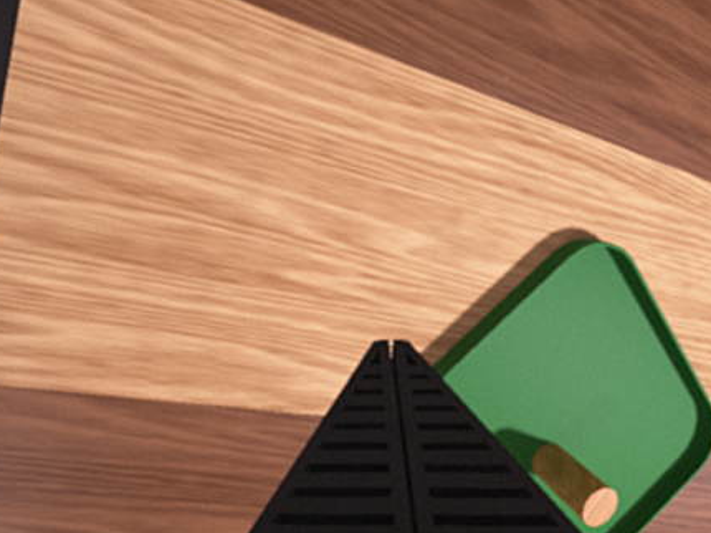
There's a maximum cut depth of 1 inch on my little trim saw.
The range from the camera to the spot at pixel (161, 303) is 9.5 inches.
